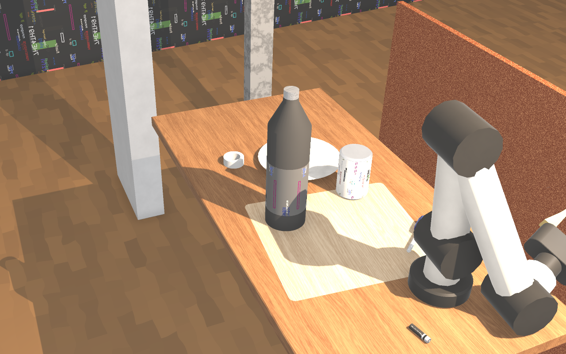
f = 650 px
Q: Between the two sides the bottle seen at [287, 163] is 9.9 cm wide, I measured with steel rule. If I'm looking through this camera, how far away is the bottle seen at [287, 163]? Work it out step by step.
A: Physical size = 9.9 cm (given)
Opposite edges: (266, 157), (309, 159)
Size in pixels = √((309 − 266)² + (159 − 157)²) = 43 px
Depth = focal length × physical size ÷ size in pixels = 650 × 9.9 ÷ 43 = 149.7 cm
